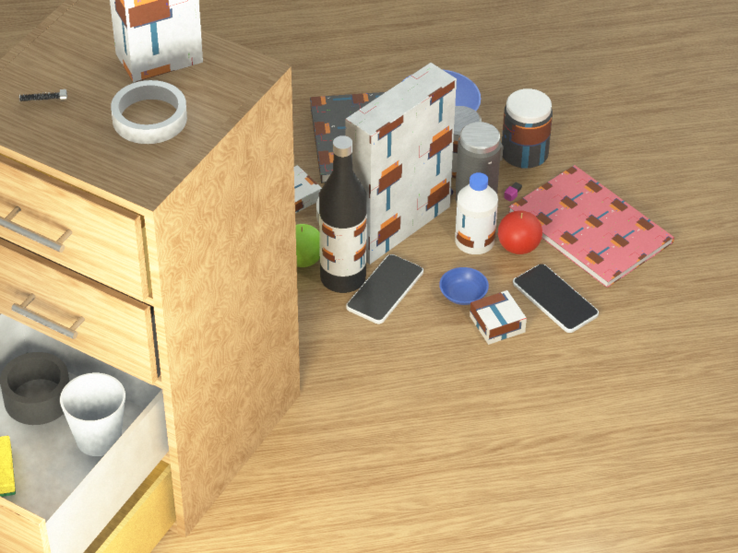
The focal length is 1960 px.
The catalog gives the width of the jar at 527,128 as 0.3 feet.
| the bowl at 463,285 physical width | 0.3 feet. |
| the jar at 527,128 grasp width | 0.3 feet. |
